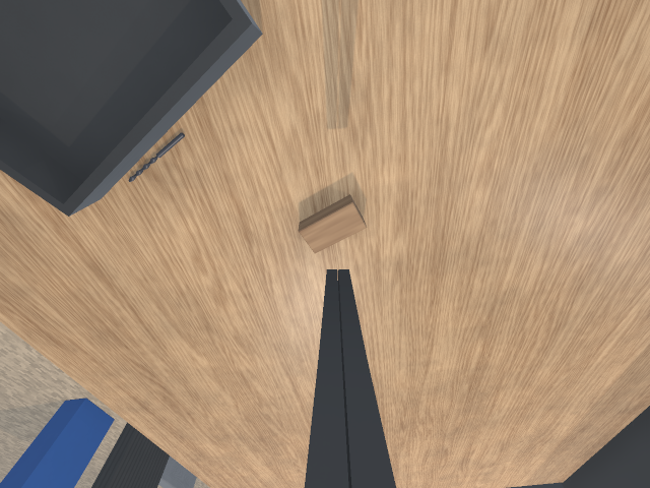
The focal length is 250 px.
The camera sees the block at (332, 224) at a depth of 0.2m.
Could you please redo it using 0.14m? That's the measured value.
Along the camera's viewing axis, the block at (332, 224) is 0.14m out.
